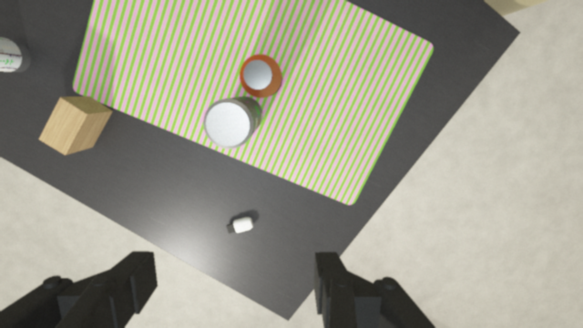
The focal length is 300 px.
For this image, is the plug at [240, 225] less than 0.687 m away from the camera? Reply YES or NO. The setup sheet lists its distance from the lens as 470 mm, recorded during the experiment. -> YES
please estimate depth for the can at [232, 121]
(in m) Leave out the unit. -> 0.311
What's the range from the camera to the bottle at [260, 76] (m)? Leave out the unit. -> 0.318
